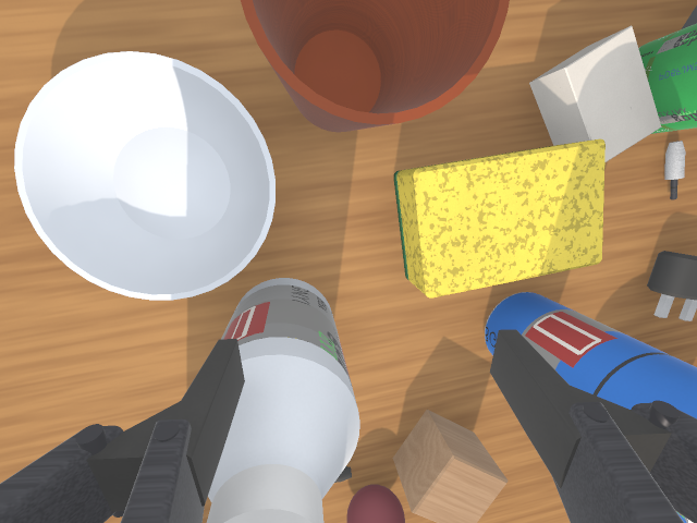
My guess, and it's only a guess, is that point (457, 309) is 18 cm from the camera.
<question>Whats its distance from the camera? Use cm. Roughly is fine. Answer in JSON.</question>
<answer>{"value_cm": 23}</answer>
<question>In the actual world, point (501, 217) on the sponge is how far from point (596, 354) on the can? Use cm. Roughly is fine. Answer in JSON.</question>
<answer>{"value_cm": 8}</answer>
